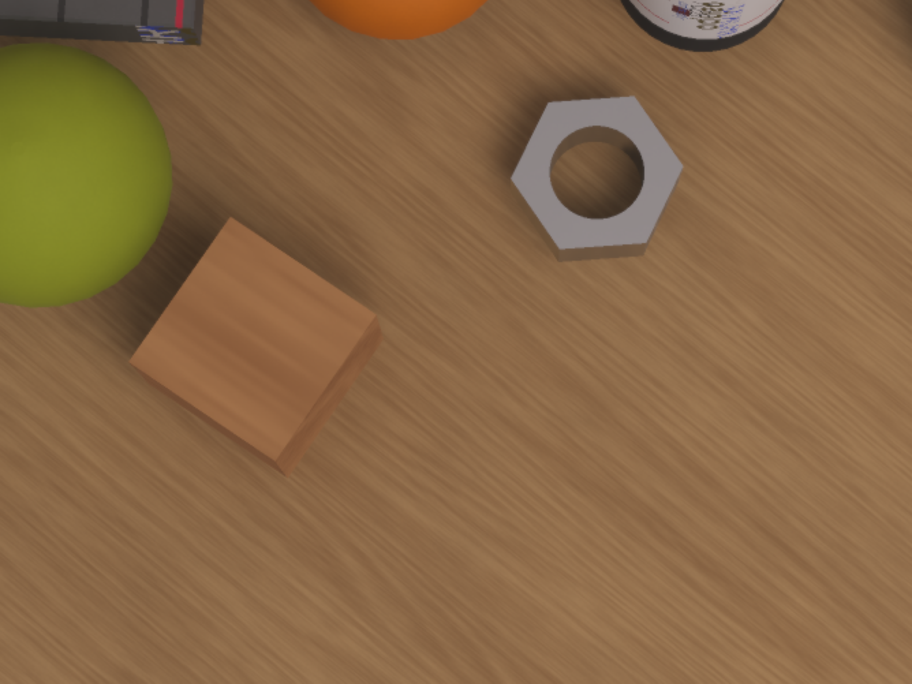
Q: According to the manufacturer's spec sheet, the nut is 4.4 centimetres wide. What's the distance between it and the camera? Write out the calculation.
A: Physical size = 4.4 cm (your figure)
Endpoints: (510, 185), (680, 173)
Size in the image = √((680 - 510)² + (185 - 173)²) = 170 px
Focal length ≈ 3130 px
Depth = focal length × physical size / size in the image = 3130 × 4.4 / 170 = 81.0 cm
